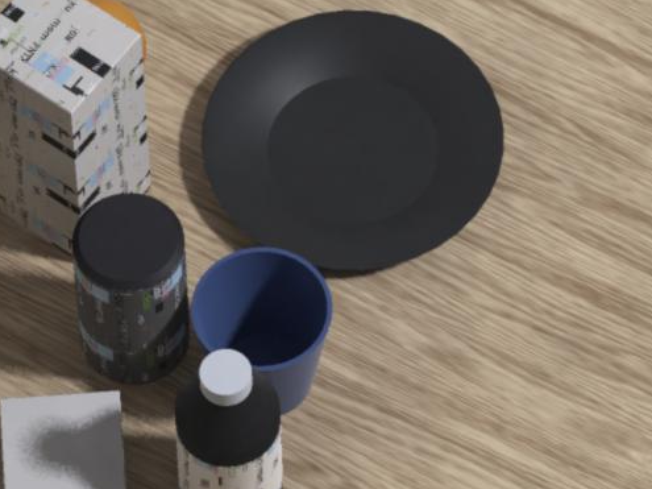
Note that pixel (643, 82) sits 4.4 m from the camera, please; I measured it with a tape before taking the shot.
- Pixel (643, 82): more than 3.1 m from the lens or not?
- Yep.
